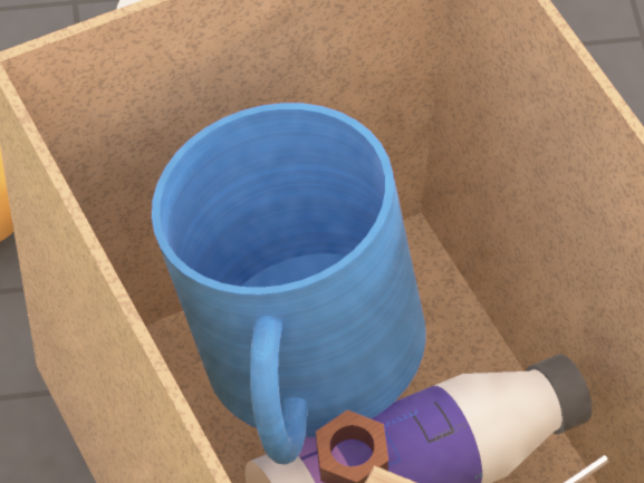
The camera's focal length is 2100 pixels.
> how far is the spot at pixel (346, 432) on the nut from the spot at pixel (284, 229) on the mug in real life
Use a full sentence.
The direct distance between the spot at pixel (284, 229) on the mug and the spot at pixel (346, 432) on the nut works out to 0.096 m.
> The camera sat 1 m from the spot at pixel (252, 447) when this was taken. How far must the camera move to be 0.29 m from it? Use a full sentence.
That comes to 0.71 m.
